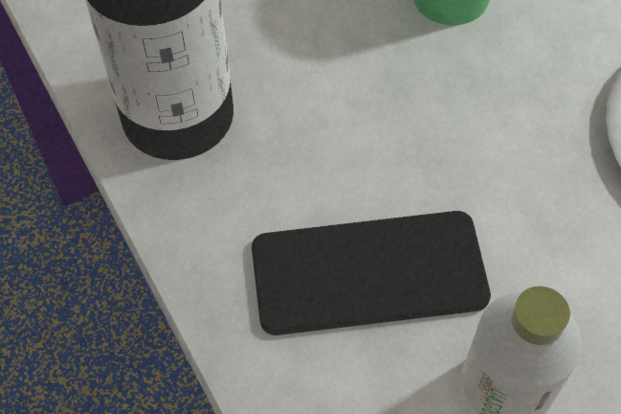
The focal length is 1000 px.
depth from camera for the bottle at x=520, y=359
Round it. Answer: 57 cm.
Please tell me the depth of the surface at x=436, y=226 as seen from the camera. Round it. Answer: 71 cm.
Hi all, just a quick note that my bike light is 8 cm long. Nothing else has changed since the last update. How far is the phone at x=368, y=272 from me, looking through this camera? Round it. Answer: 70 cm.
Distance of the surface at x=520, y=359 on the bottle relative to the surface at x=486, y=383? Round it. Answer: 4 cm.
